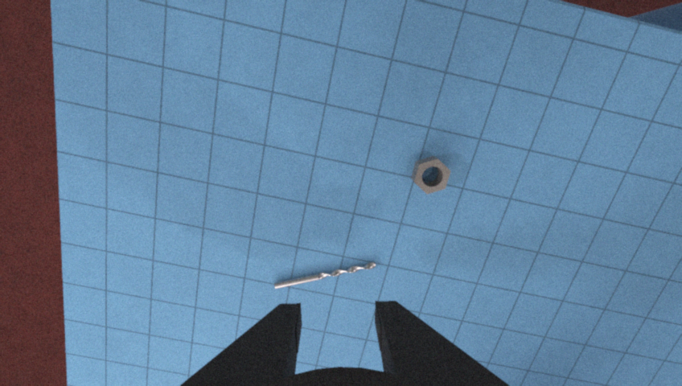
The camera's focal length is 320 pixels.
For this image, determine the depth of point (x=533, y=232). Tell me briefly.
Maybe 17.3 cm.
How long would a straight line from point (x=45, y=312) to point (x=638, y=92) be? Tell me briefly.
approx 137.7 cm
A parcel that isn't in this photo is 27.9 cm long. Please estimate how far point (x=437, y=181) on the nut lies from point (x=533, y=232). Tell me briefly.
About 6.4 cm apart.
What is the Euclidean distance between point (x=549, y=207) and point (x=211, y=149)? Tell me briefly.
Close to 18 cm.
